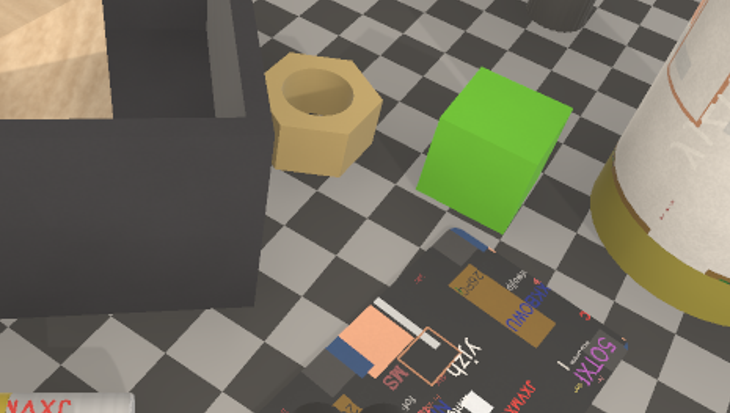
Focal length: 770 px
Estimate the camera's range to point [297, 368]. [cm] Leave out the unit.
18
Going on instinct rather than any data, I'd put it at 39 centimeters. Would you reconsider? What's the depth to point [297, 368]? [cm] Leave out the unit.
18
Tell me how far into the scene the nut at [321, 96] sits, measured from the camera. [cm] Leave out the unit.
23
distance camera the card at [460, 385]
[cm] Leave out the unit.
18
